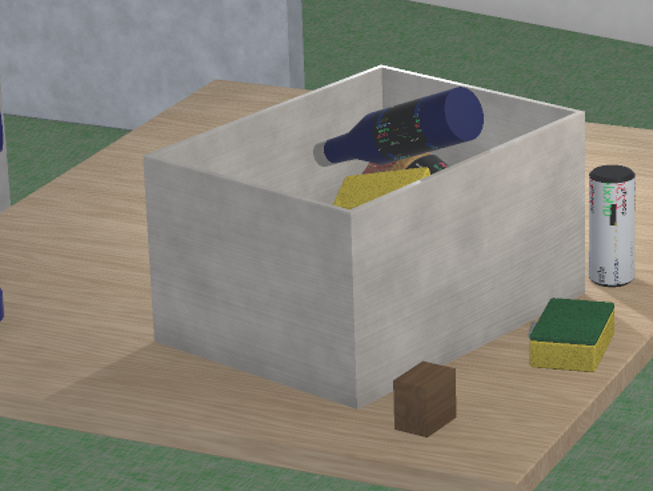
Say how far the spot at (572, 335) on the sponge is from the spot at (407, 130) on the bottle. 1ft
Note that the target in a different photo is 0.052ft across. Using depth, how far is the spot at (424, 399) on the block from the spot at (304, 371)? 0.6ft
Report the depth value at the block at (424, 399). 9.2ft
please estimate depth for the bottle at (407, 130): 10ft
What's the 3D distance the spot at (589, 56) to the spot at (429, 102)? 11.7ft
